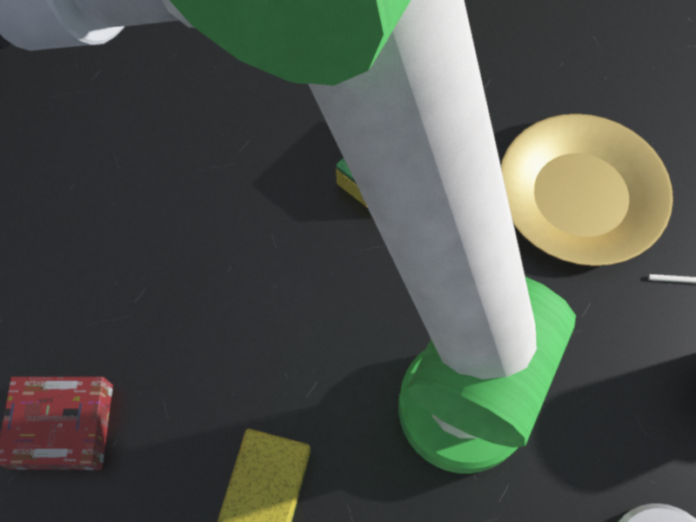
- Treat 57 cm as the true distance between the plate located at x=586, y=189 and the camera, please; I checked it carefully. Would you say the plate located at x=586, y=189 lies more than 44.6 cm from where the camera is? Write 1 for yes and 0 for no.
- 1
